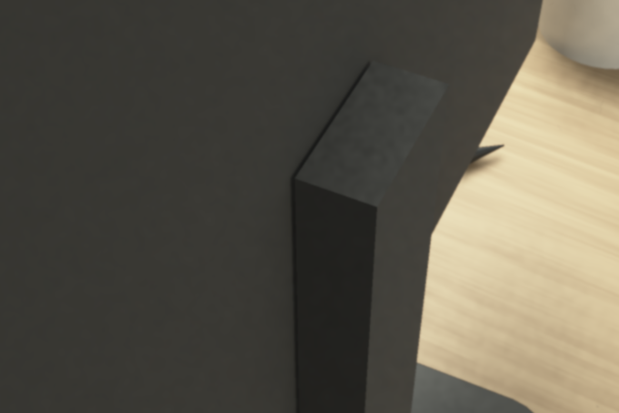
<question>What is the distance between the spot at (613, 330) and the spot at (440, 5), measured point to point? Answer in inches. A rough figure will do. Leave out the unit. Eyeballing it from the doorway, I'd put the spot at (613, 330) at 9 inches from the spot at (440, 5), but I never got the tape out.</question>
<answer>11</answer>
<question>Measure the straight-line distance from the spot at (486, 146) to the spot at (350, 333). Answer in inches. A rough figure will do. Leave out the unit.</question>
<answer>15</answer>
